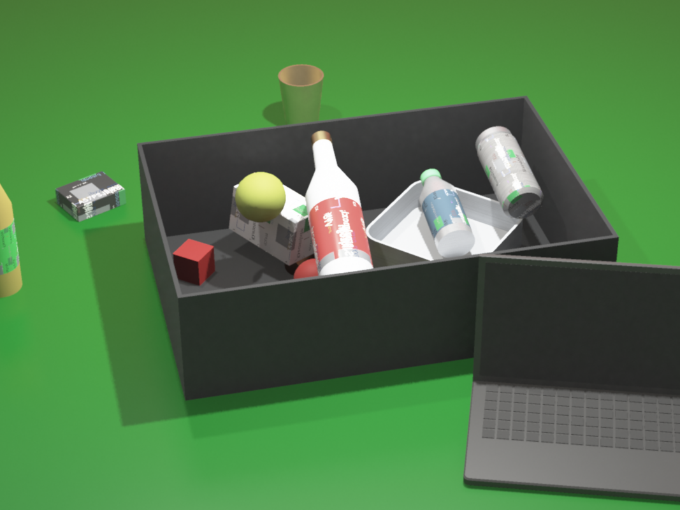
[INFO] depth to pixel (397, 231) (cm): 263
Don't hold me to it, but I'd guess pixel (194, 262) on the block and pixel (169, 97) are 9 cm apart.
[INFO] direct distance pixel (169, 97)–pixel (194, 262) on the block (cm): 57
